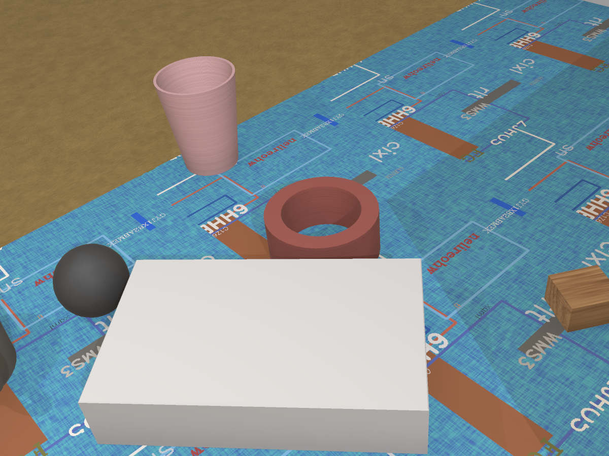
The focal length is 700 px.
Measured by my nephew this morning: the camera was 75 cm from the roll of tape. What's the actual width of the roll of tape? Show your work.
Distance ≈ 75.0 cm (your figure)
Edges: (264, 218), (379, 217)
Apparent span = √((379 - 264)² + (218 - 217)²) = 115 px
Physical span = distance · apparent span / focal length = 75.0 · 115 / 700 = 12.3 cm
